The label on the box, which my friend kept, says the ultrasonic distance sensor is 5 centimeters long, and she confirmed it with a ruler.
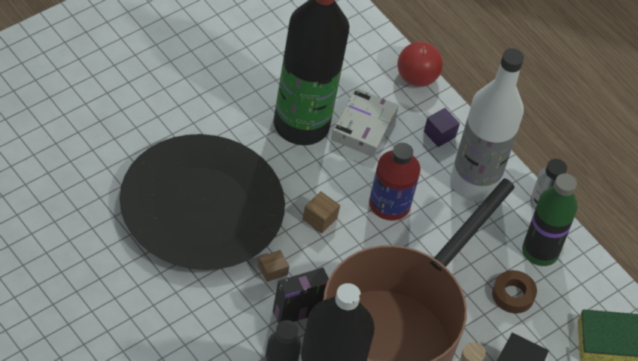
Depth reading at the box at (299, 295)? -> Estimated at 279 centimeters.
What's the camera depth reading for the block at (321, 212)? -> Close to 292 centimeters.
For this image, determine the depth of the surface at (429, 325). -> The surface at (429, 325) sits about 286 centimeters away.
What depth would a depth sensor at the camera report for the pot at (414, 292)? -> The pot at (414, 292) sits about 287 centimeters away.
